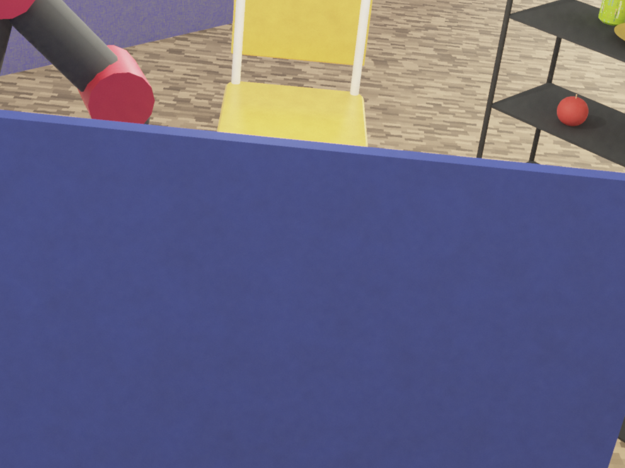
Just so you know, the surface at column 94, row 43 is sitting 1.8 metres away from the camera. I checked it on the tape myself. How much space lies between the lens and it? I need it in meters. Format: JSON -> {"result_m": 1.8}
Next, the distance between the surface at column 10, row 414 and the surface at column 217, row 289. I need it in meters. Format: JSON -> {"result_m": 0.38}
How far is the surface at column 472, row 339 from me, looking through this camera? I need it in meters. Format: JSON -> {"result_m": 1.45}
